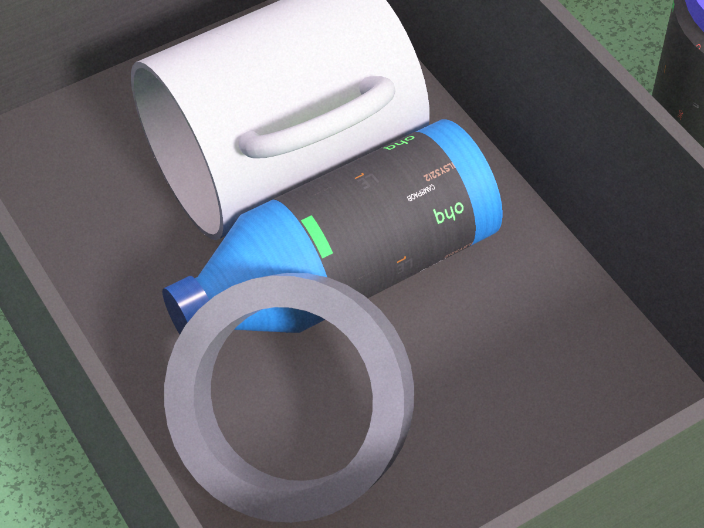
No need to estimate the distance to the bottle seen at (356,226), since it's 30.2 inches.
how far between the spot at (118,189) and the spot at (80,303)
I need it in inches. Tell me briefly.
3.1 inches
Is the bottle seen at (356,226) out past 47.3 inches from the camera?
No
